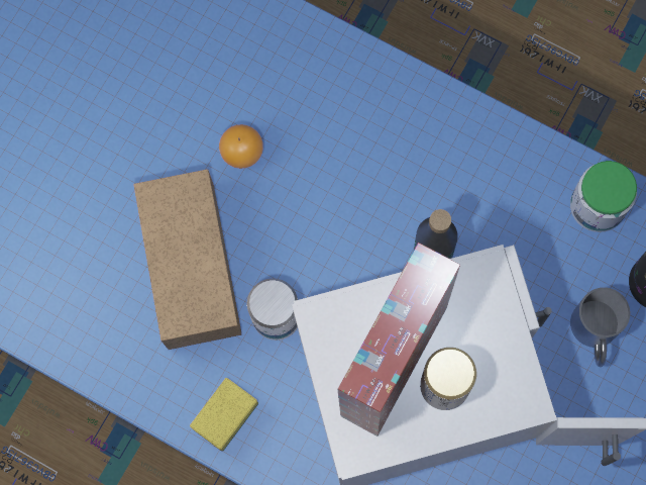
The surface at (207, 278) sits 2.08 metres from the camera.
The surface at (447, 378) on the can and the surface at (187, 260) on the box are 0.51 metres apart.
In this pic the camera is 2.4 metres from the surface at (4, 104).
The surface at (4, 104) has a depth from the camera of 2.4 metres.
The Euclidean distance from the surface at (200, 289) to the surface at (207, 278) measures 0.02 metres.
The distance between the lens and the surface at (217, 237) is 2.24 metres.
